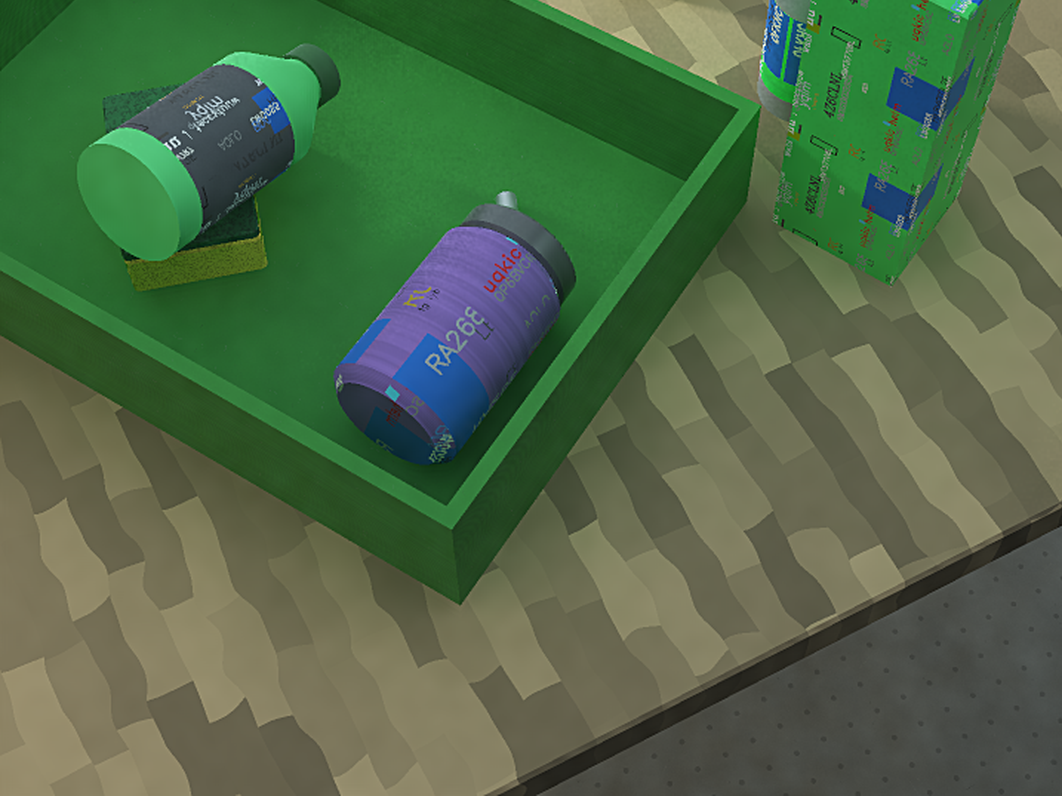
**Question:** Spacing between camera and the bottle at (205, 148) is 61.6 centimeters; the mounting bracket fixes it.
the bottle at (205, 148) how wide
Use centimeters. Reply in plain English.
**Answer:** 4.6 centimeters wide.

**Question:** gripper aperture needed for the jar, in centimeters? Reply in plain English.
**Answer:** 5.1 centimeters

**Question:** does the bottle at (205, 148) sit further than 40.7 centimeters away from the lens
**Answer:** Yes.

